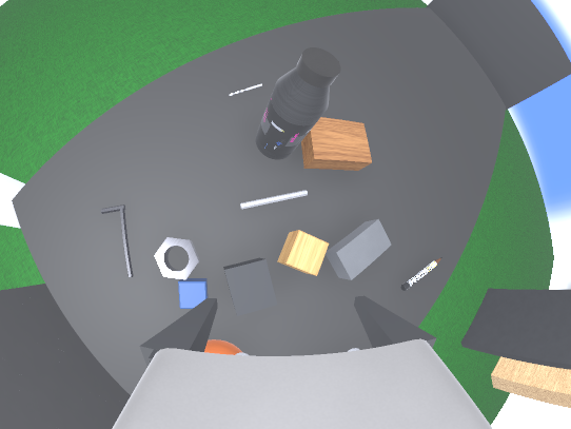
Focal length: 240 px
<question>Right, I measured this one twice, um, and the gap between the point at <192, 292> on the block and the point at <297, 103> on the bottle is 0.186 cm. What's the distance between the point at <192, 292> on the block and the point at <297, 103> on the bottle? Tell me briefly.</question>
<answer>That 0.186 cm doesn't fit this picture. I'd estimate 0.186 meters.</answer>
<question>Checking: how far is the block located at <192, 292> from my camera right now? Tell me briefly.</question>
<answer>I'd estimate 0.197 meters.</answer>
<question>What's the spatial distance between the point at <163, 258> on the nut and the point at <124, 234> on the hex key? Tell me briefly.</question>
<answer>The distance is about 0.055 meters.</answer>
